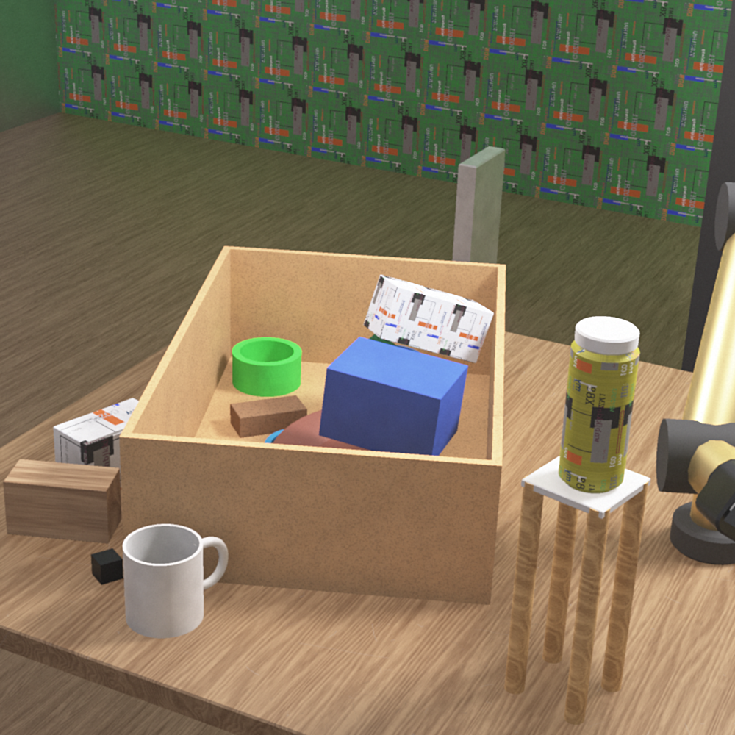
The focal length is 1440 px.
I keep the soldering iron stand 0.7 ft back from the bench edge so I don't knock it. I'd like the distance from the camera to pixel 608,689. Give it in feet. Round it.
Close to 5 ft.
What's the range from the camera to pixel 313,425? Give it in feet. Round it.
Estimated at 6 ft.
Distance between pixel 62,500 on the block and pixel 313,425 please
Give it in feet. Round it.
About 1 ft apart.
